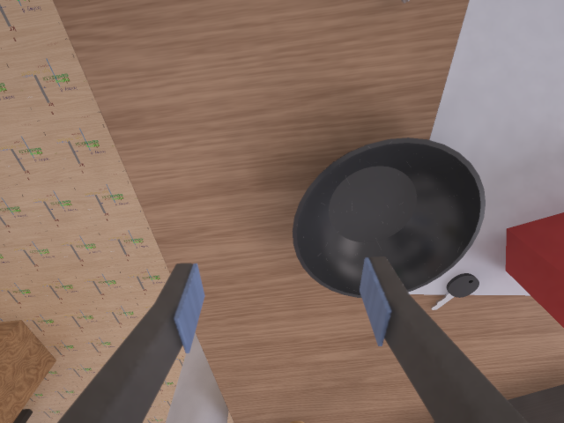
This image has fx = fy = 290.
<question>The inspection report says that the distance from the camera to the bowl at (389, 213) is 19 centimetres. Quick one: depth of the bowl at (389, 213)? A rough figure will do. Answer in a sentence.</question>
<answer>No need to estimate: it's 19 centimetres.</answer>
